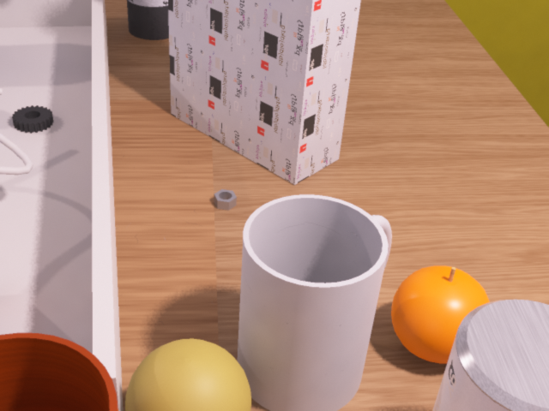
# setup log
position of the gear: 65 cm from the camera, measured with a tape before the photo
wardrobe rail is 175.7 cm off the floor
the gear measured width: 3.5 cm
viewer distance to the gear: 65 cm
